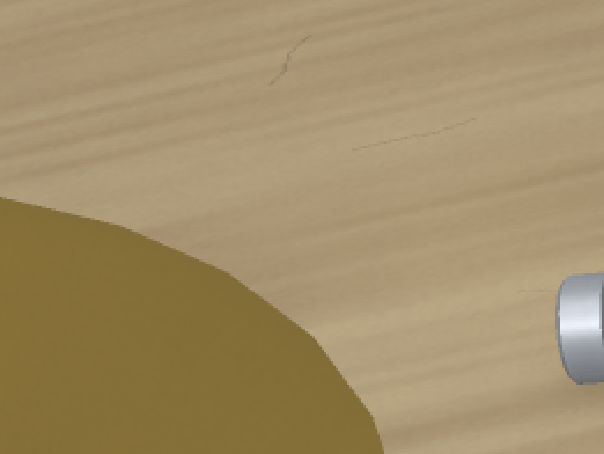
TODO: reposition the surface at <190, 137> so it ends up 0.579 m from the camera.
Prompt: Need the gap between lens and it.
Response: 0.522 m.

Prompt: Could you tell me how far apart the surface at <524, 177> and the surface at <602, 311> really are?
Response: 0.043 m.

